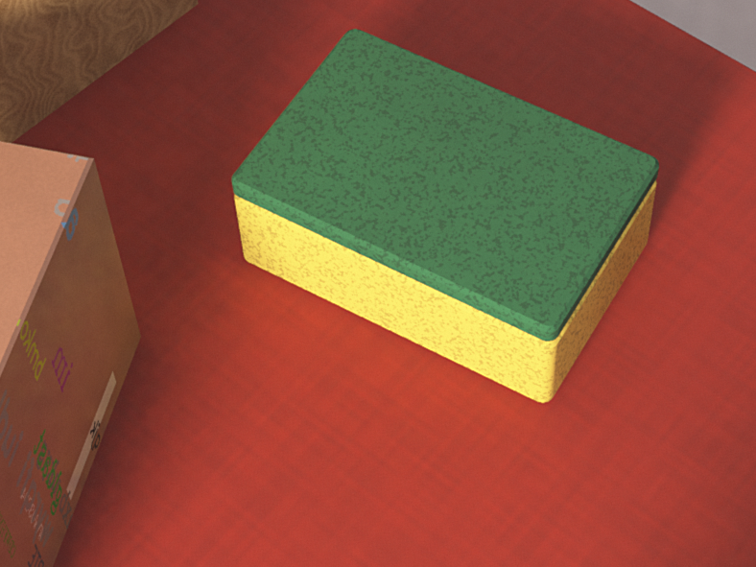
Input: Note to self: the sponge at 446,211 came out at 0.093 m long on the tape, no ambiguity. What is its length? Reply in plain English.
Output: 0.093 m.
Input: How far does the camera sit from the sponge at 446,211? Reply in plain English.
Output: The camera is 0.424 m from the sponge at 446,211.
